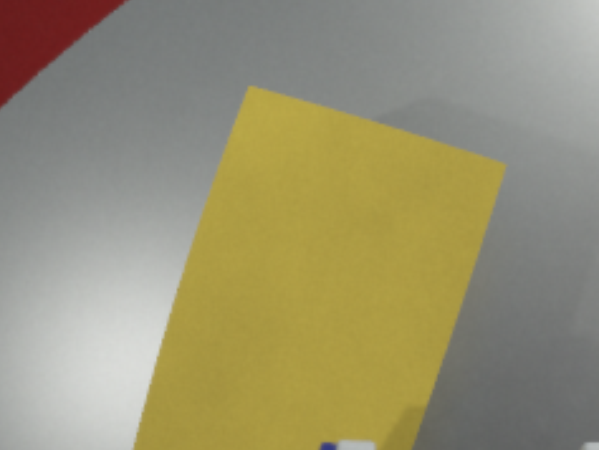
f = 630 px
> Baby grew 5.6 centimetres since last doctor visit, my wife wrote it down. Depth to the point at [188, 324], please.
Seen from the camera, the point at [188, 324] lies at a depth of 13.4 centimetres.
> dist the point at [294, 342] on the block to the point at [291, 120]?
A straight line from the point at [294, 342] on the block to the point at [291, 120] would be 4.7 centimetres long.
